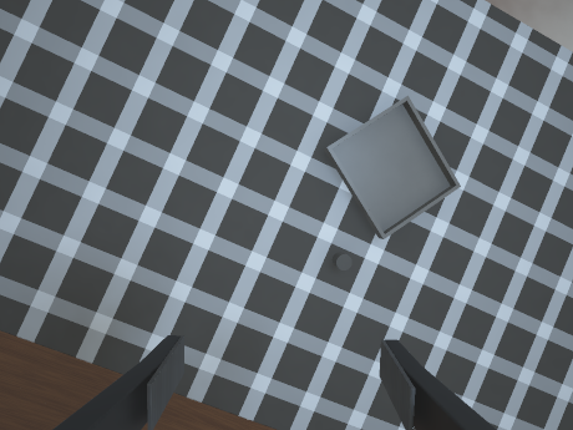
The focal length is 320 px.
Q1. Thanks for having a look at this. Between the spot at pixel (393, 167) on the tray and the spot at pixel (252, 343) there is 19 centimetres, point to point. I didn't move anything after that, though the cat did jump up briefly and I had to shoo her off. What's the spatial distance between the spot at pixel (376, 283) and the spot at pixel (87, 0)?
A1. 32.3 centimetres

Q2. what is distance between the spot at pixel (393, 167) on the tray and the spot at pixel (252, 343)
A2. 19 centimetres

